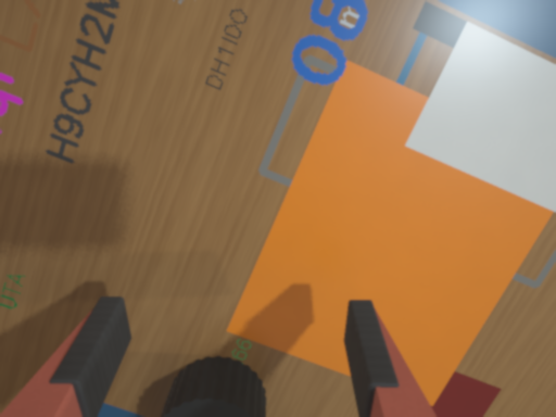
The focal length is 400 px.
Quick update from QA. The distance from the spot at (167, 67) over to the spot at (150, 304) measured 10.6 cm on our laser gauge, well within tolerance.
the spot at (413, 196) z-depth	17.5 cm
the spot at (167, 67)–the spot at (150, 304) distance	10.6 cm
